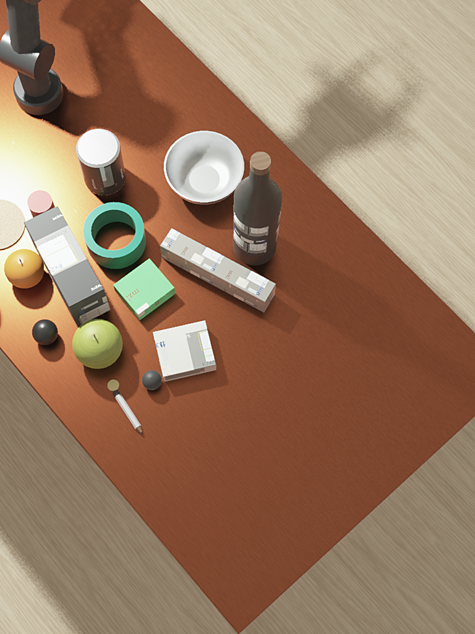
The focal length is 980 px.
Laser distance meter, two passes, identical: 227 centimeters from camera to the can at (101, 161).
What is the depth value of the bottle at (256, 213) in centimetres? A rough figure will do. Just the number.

210

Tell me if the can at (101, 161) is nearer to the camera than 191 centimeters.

no

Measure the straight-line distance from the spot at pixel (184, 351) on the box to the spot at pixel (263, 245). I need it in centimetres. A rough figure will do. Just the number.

30

